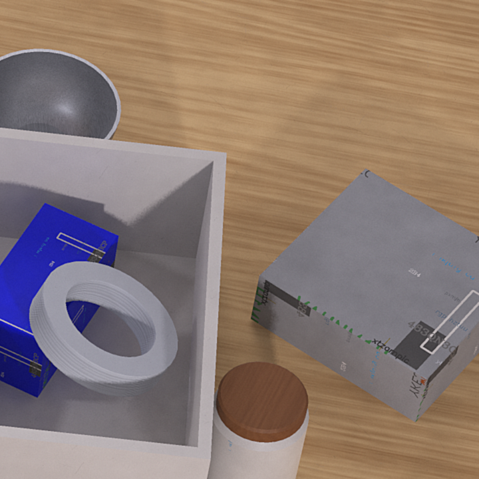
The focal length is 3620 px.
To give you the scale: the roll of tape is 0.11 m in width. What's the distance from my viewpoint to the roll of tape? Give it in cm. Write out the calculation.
Actual size ≈ 11.0 cm (from the question)
Edge pixels: (40, 287), (166, 371)
Apparent size = √((166 − 40)² + (371 − 287)²) = 151 px
Distance from the camera = focal length × actual size / apparent size = 3620 × 11.0 / 151 = 263.7 cm
